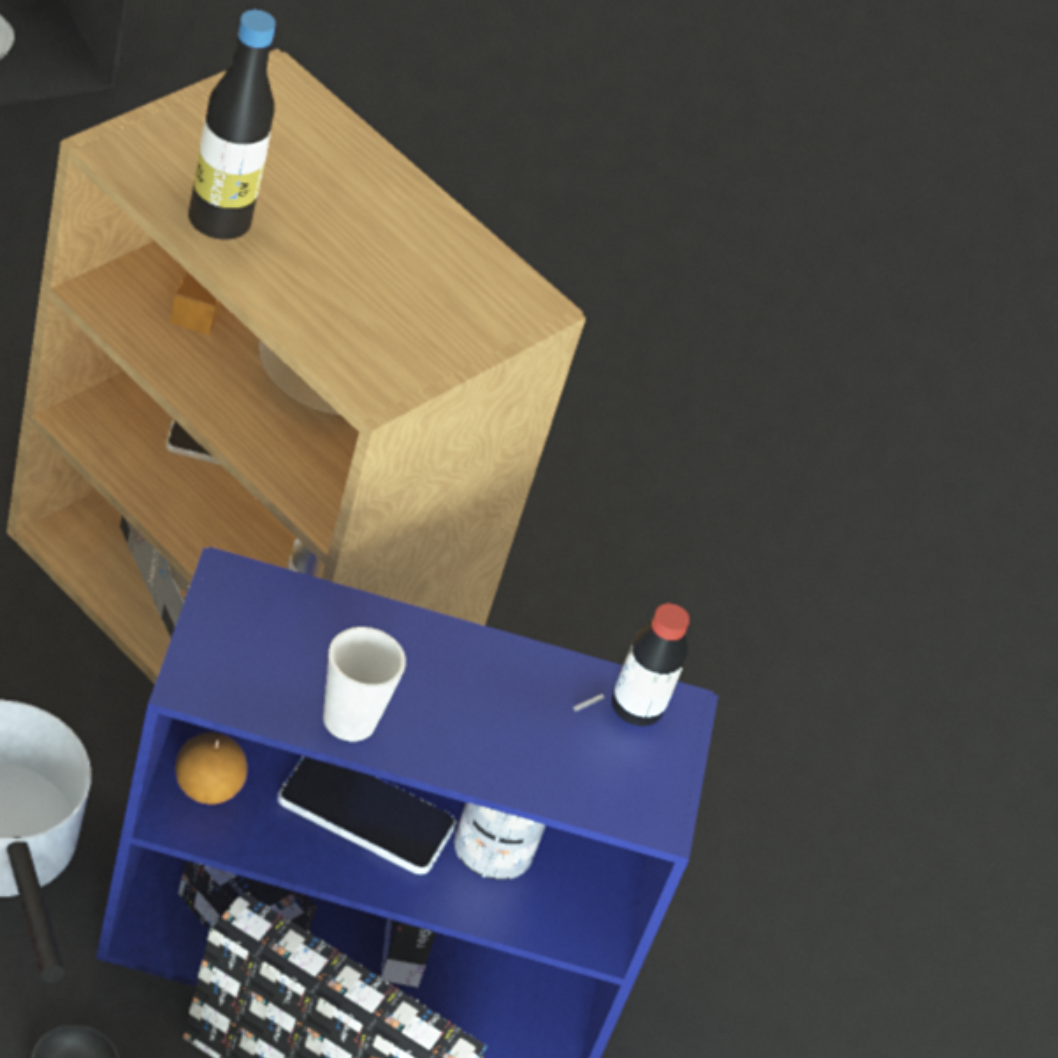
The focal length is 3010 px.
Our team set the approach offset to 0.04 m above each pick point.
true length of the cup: 0.1 m
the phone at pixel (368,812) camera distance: 2.8 m
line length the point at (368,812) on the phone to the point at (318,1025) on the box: 0.21 m
